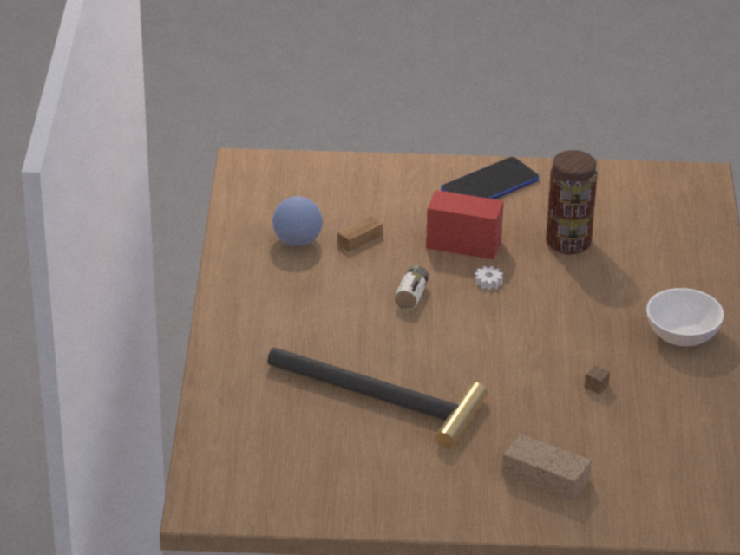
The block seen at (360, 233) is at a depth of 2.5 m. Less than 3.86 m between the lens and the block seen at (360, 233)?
Yes.
